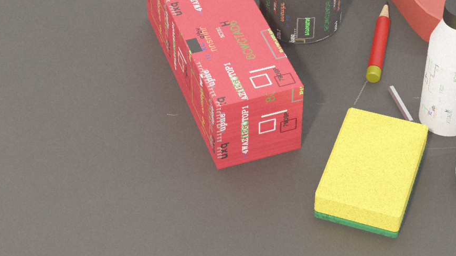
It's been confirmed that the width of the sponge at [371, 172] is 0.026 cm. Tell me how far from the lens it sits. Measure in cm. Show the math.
0.026 cm can't be right, so I'll go by the picture.
Physical span ≈ 6.7 cm
Opposite edges: (329, 158), (413, 184)
Apparent span = √((413 - 329)² + (184 - 158)²) = 88 px
Focal length ≈ 1140 px
Distance from the camera = focal length · physical span / apparent span = 1140 · 6.7 / 88 = 86.8 cm
